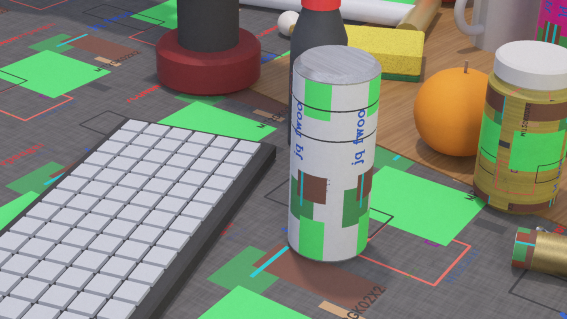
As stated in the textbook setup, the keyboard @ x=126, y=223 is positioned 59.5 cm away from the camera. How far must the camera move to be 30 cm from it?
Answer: It works out to 29.5 cm.
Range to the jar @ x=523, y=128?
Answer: That's 60.5 cm.
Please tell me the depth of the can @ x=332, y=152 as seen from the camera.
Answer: The camera is 54.5 cm from the can @ x=332, y=152.
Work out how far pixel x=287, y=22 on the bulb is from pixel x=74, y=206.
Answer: I get 37.8 cm.
